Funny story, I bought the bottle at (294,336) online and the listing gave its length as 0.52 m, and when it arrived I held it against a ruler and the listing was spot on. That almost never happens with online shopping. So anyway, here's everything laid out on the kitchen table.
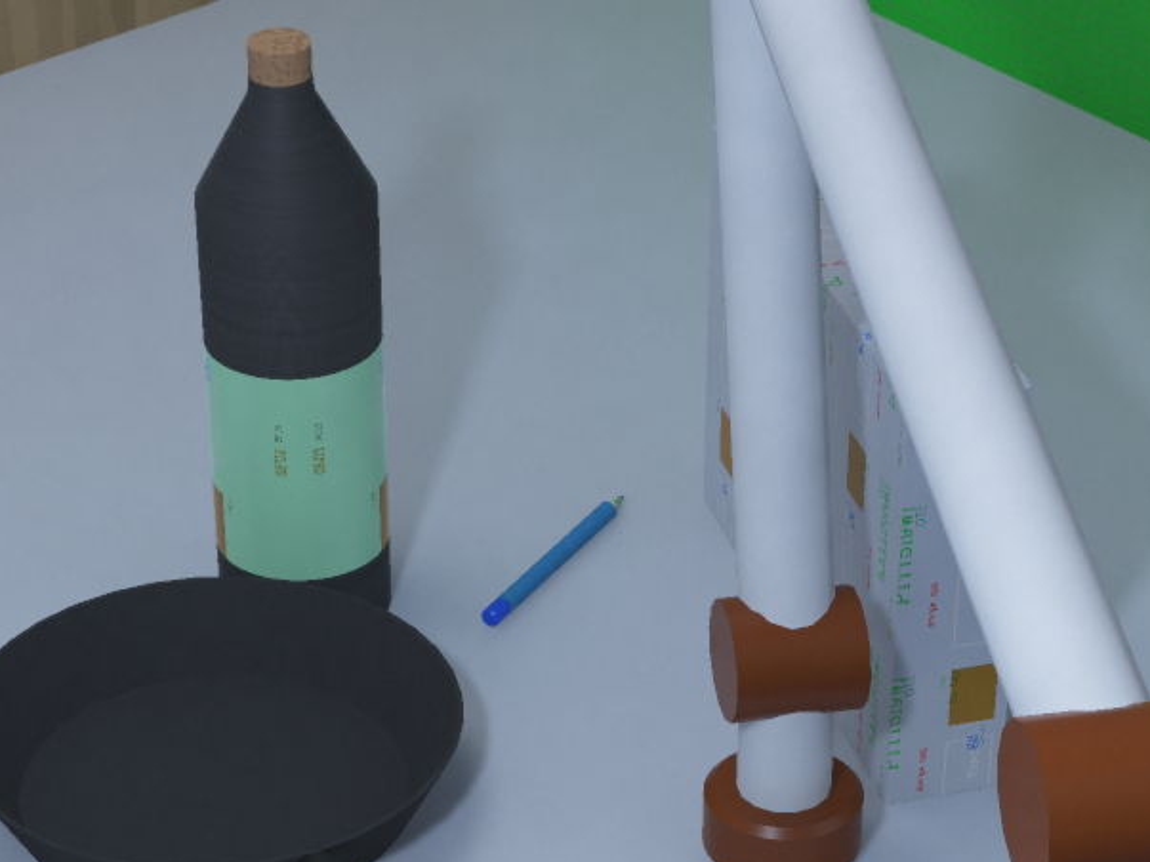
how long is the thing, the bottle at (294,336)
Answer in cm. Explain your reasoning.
Real span ≈ 52.0 cm (given)
So the length is 52.0 cm.
